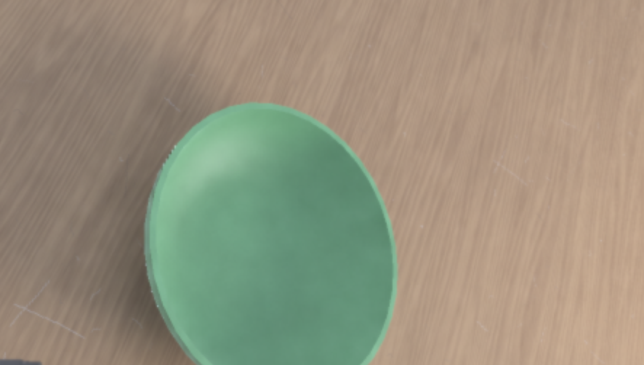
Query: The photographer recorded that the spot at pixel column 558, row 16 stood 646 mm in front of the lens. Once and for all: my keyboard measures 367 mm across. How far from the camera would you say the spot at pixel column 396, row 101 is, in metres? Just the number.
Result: 0.507
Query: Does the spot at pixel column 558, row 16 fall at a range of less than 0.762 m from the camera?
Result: Yes.
